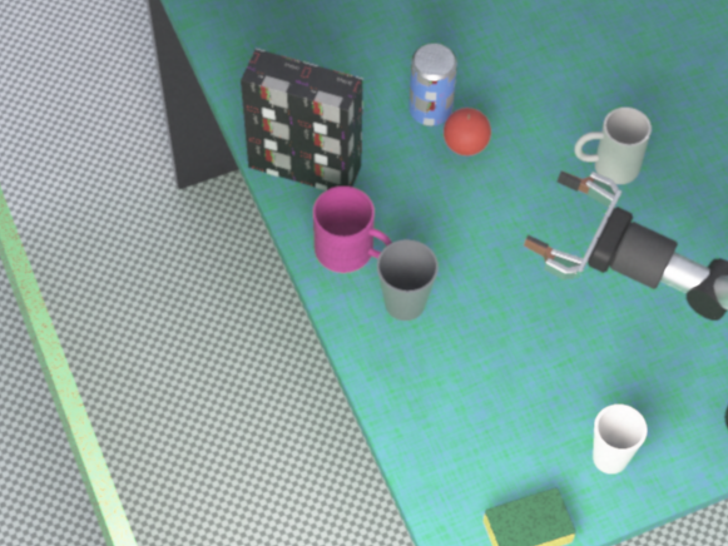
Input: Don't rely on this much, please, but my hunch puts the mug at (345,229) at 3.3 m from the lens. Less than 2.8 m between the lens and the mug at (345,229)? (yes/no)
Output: Yes.
